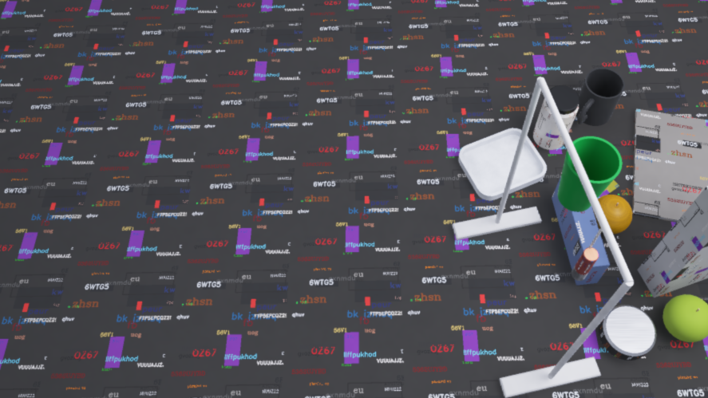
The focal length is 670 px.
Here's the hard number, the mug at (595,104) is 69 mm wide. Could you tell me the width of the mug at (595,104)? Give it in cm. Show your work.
Physical size ~ 6.9 cm (your figure)
So the width is 6.9 cm.
